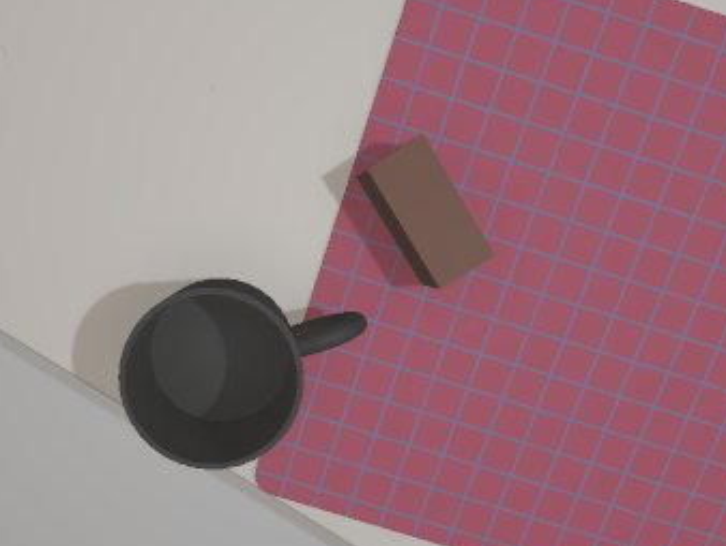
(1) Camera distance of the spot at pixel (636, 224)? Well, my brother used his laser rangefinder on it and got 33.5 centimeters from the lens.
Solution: 33.5 centimeters
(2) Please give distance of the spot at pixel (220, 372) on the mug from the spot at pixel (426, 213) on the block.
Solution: 11.8 centimeters
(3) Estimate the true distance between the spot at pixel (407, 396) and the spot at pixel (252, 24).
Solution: 18.6 centimeters
